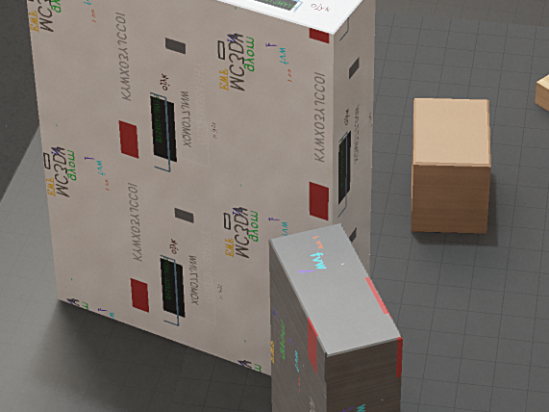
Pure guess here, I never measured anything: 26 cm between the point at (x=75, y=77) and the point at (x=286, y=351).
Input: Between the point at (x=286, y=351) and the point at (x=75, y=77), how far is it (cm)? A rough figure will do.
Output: 20 cm or so.
